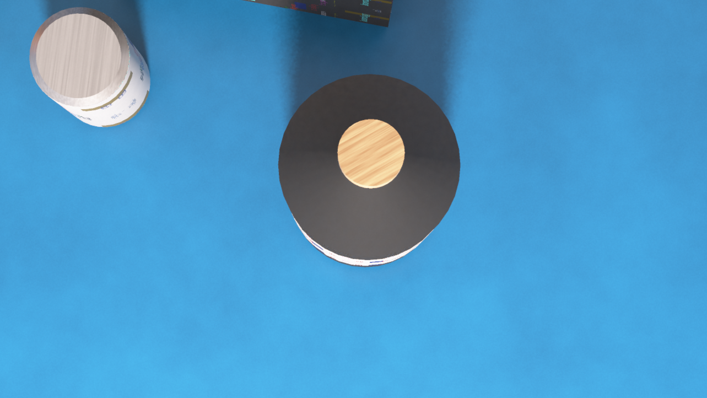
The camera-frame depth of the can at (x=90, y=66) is 1175 millimeters.
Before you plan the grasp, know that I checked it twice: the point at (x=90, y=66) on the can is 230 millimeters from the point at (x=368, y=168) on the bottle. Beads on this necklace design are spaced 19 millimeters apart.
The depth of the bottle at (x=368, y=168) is 960 millimeters.
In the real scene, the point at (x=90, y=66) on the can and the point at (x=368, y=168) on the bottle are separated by 230 millimeters, point to point.
